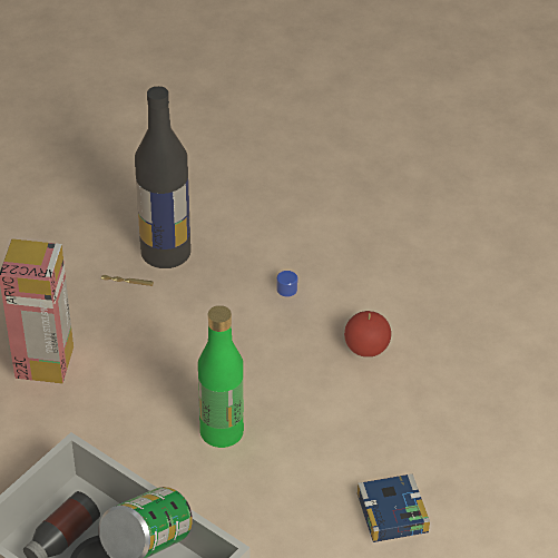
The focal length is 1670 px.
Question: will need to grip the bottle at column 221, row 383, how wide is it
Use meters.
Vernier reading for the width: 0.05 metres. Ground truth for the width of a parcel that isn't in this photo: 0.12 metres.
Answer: 0.05 metres

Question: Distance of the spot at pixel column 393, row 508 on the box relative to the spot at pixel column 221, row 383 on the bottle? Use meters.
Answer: ~0.24 metres

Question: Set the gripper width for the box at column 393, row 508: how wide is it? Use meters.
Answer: ~0.07 metres

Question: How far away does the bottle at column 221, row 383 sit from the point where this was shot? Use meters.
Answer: ~1.87 metres

